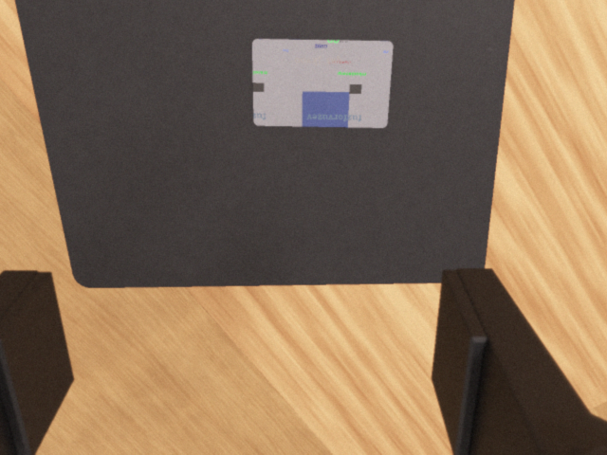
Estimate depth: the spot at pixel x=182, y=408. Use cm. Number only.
156.2
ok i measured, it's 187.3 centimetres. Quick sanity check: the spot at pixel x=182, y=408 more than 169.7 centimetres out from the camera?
Yes
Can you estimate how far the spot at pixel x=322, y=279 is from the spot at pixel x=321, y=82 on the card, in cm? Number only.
16.9
